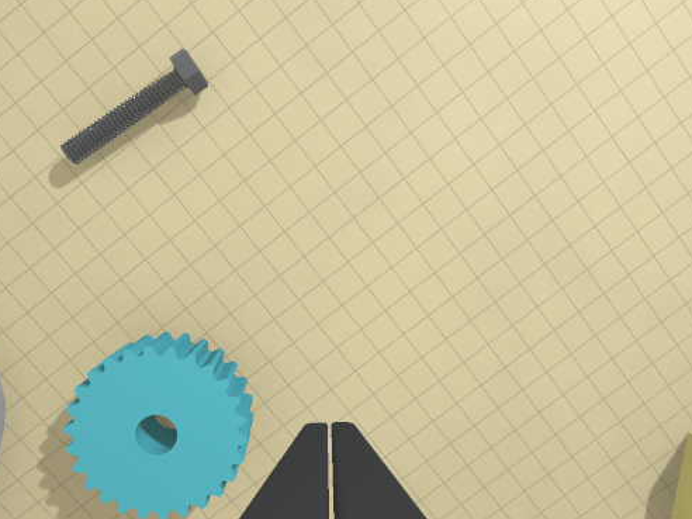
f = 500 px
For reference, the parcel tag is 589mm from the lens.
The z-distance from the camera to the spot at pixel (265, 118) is 173mm.
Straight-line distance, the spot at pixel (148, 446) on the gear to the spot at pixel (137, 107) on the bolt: 112mm.
